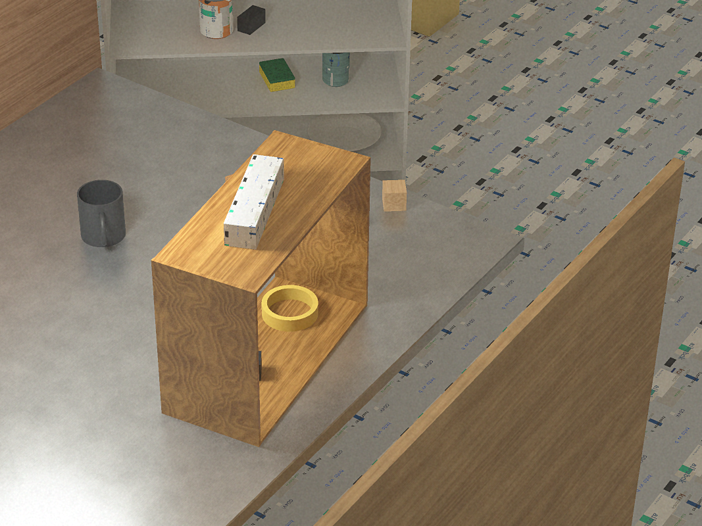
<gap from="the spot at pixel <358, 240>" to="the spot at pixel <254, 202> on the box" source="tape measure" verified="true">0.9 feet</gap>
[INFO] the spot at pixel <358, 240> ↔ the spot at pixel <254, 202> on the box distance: 0.9 feet
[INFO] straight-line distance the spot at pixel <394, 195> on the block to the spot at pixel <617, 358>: 1.5 feet
